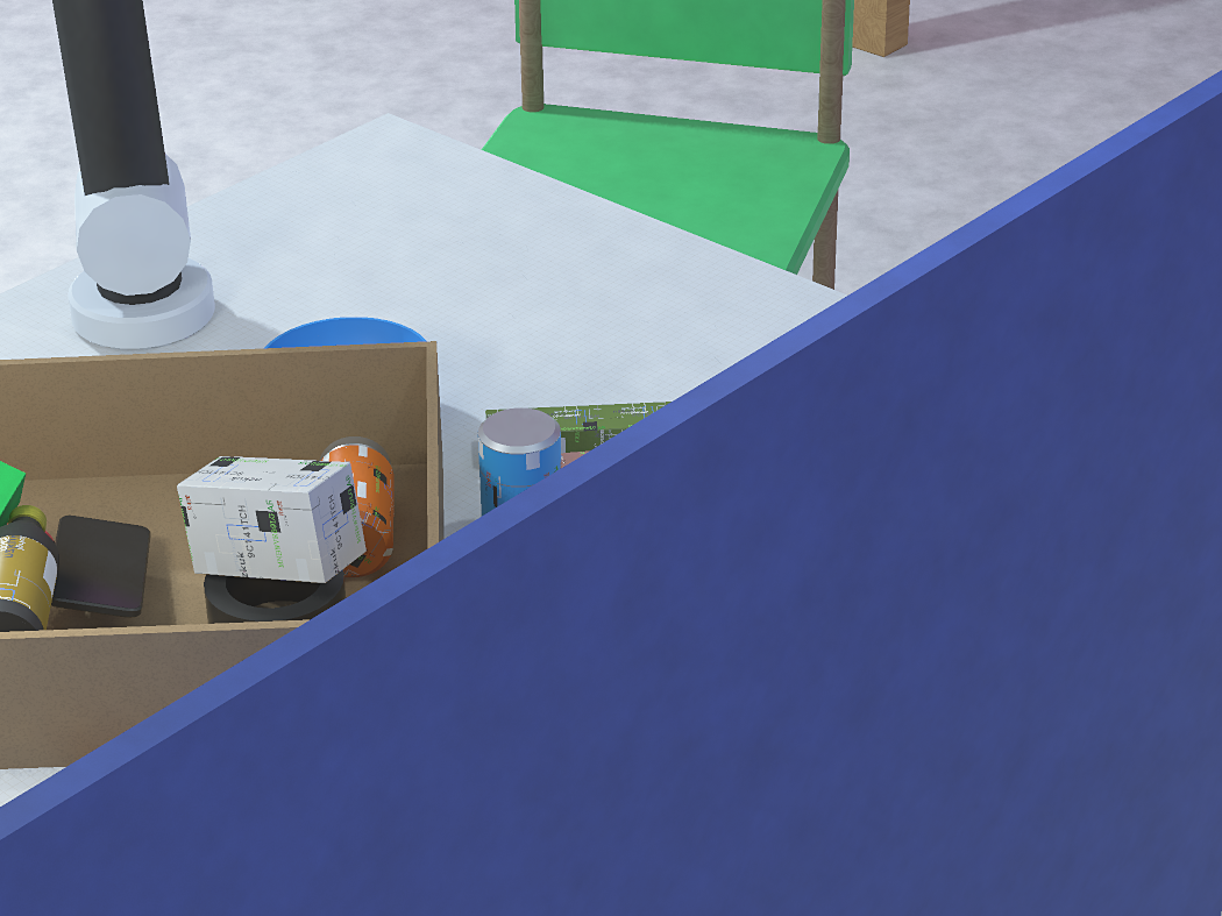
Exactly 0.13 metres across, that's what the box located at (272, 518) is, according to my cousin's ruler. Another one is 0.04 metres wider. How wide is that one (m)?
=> 0.17 metres.
